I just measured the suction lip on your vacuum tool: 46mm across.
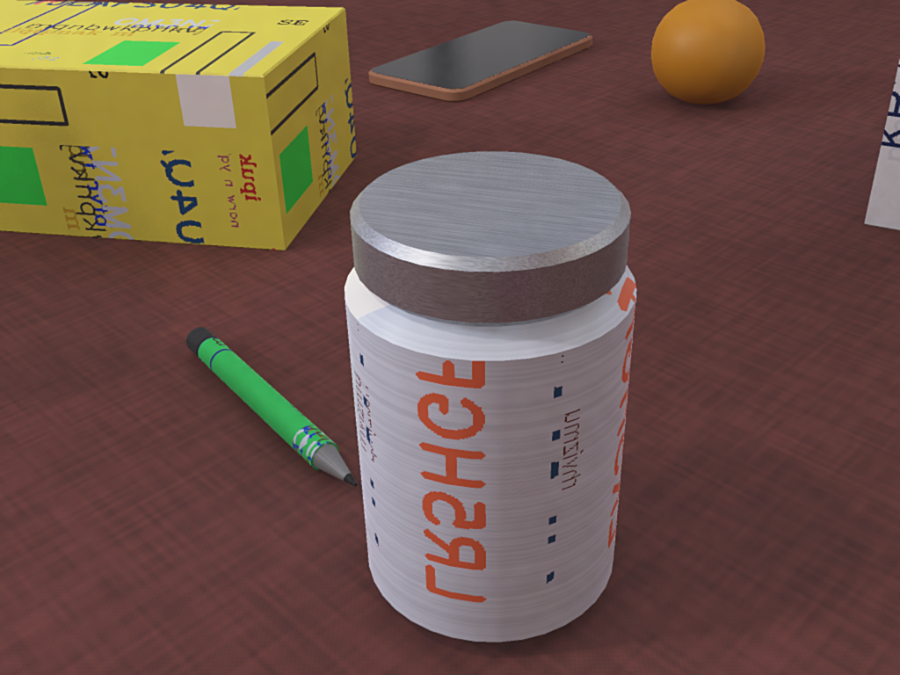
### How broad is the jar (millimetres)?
60

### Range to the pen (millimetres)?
309

